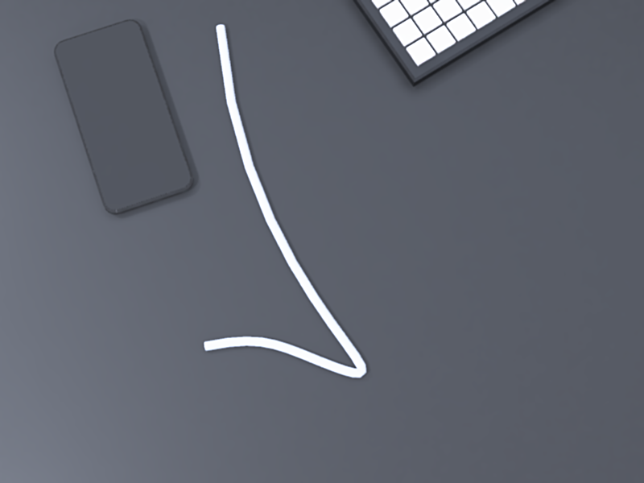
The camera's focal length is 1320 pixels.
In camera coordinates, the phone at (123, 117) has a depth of 103 centimetres.
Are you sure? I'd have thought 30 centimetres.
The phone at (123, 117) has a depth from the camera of 103 centimetres.
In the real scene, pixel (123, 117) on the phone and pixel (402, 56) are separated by 22 centimetres, point to point.
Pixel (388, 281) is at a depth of 100 centimetres.
